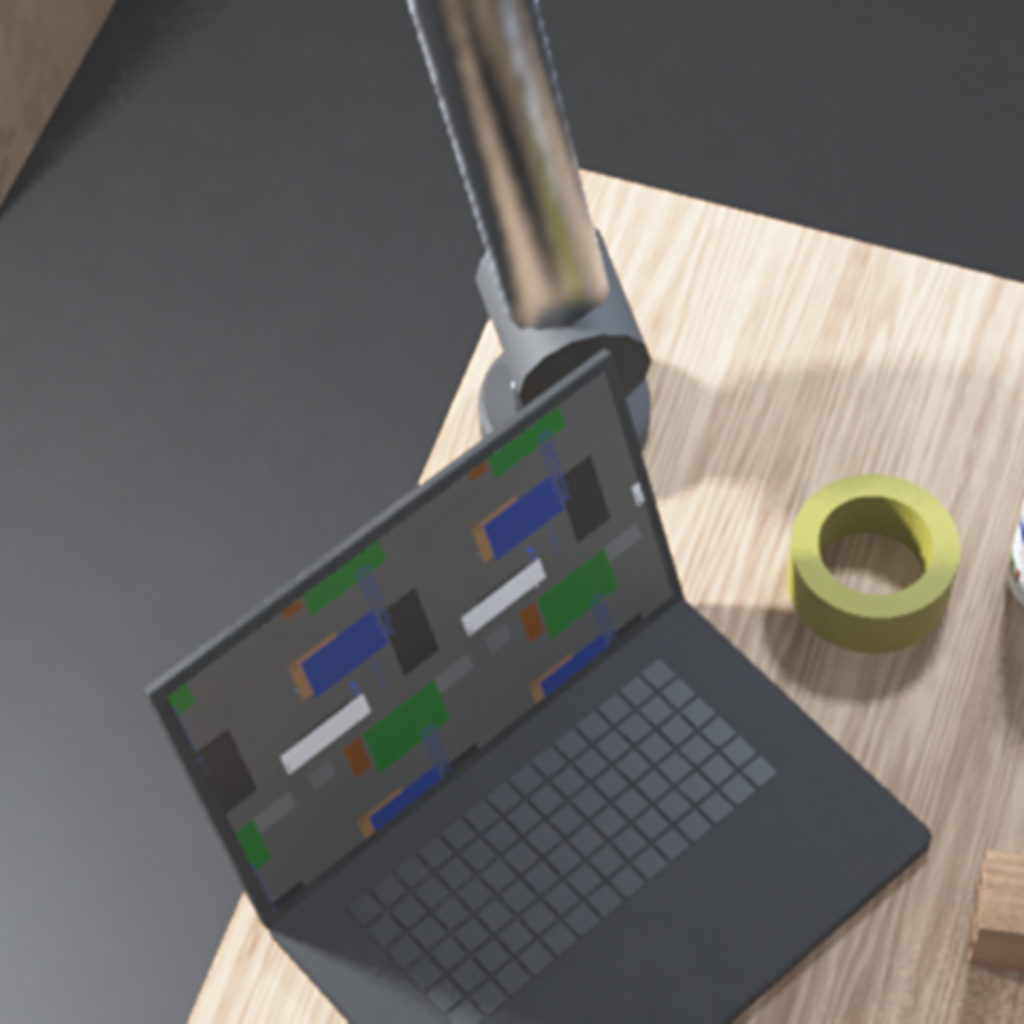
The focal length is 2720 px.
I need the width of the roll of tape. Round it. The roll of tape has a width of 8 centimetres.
According to the information above, 8 centimetres.
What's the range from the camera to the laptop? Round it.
128 centimetres.
